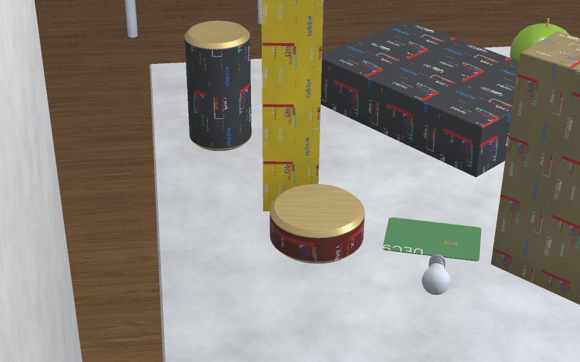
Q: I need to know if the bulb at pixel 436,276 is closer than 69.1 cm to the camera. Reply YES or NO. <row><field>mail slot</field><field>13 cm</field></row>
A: NO
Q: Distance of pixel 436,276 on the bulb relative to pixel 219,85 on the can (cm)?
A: About 31.4 cm
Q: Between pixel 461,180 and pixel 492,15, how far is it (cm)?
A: About 209.1 cm
